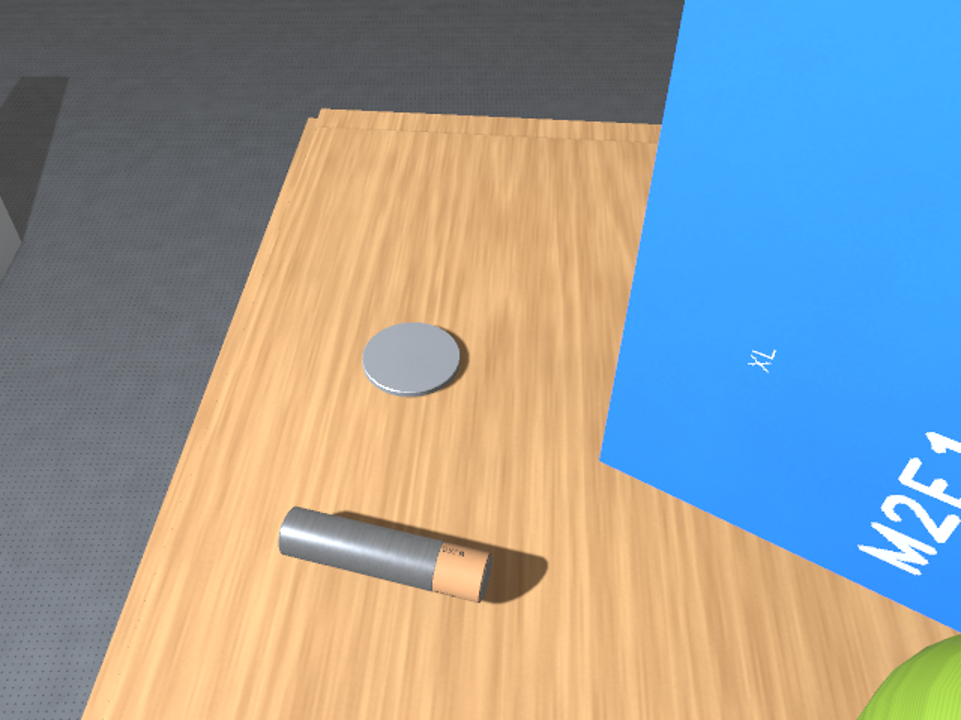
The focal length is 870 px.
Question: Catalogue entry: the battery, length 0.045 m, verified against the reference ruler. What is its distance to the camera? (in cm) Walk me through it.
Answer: Physical size: about 4.5 cm (from the question)
Edge pixels: (281, 528), (488, 578)
Apparent size = sqrt((488 - 281)^2 + (578 - 528)^2) = 213 px
Distance = focal length * physical size / apparent size = 870 * 4.5 / 213 = 18.4 cm
